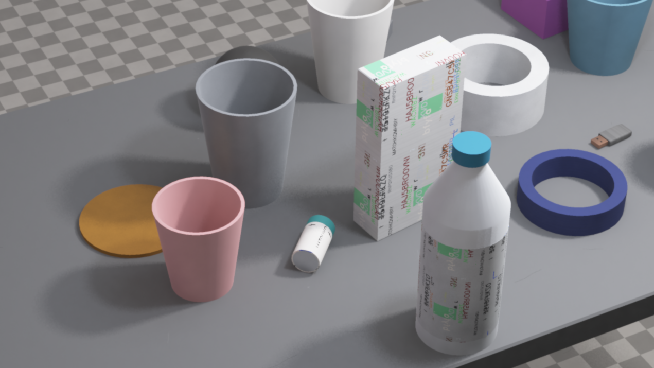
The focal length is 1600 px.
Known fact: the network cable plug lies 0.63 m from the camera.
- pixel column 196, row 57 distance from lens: 2.98 m
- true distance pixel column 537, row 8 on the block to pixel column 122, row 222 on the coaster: 0.52 m
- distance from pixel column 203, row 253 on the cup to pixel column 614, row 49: 0.53 m
